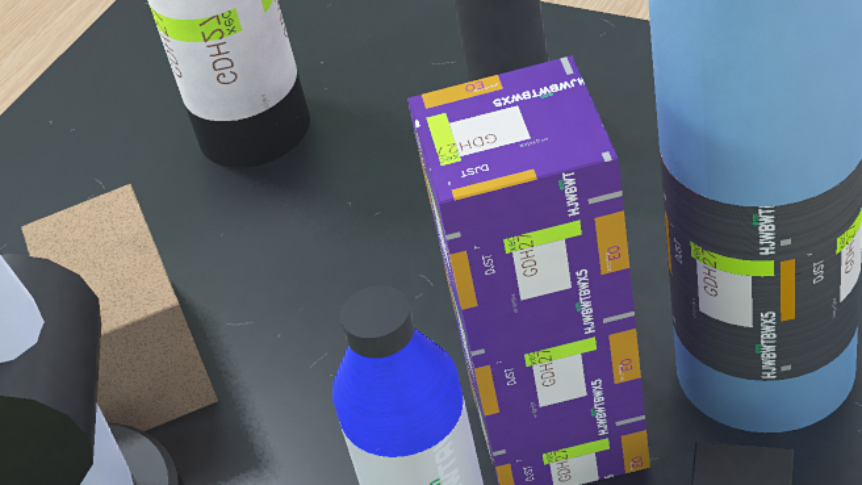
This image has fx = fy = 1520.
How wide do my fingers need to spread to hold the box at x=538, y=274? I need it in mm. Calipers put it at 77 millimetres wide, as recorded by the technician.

77 millimetres

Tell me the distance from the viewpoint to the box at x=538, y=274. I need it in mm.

650 millimetres

